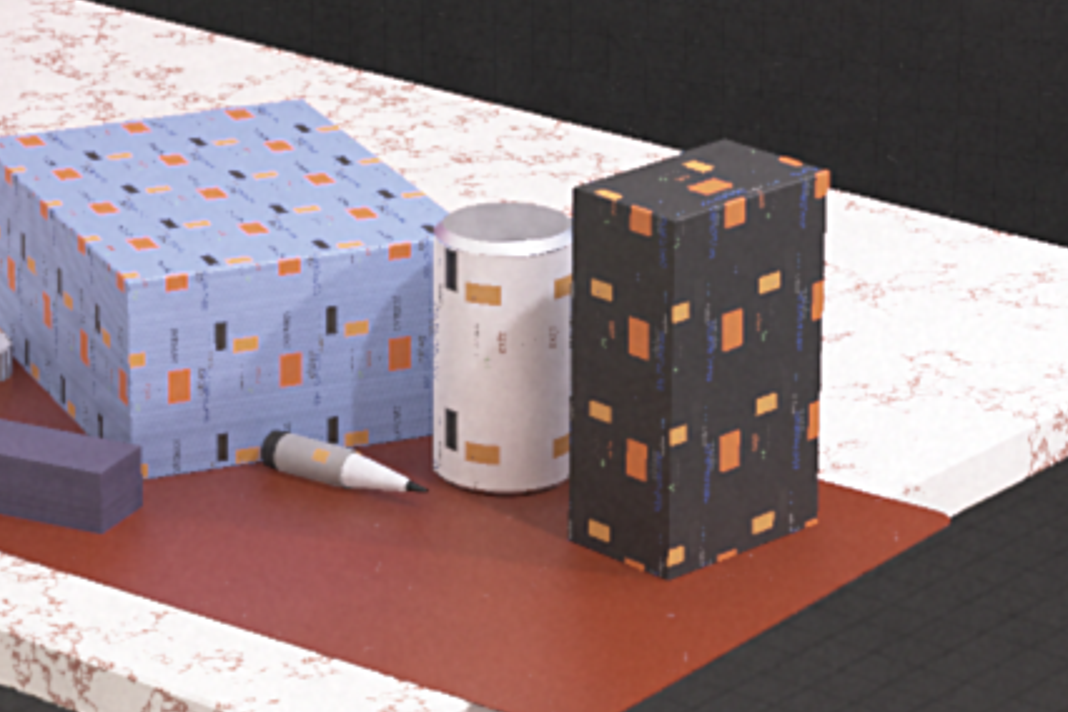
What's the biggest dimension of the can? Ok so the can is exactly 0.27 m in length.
0.27 m.
